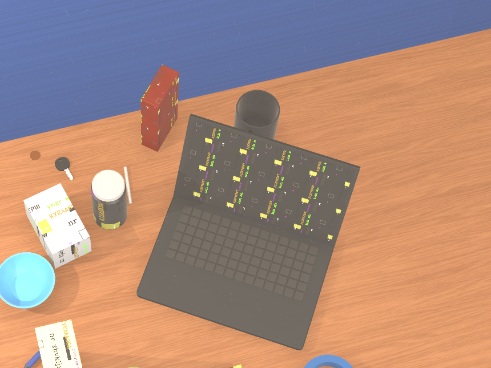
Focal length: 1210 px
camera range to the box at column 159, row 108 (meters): 2.19
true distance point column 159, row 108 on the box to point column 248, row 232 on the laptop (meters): 0.29
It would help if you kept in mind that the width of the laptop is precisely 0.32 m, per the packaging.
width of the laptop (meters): 0.32
